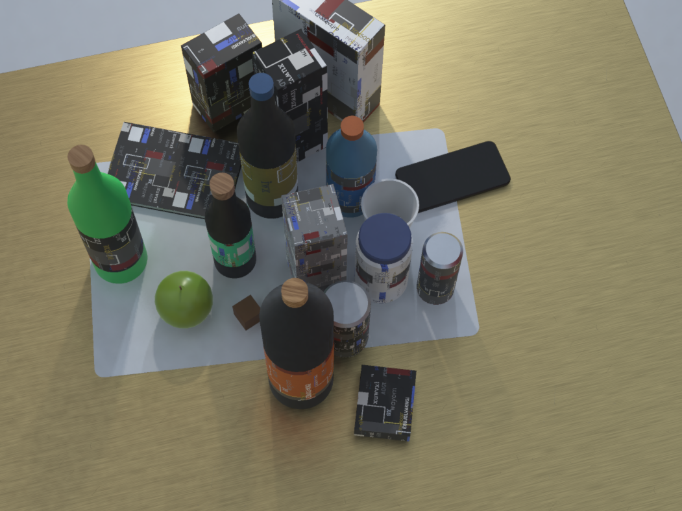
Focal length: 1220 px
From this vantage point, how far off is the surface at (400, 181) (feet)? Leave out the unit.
5.5
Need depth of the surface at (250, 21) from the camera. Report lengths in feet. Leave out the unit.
8.9
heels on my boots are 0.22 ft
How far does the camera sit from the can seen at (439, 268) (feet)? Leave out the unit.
5.2
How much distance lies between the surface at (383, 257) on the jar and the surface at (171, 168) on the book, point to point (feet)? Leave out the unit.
1.3
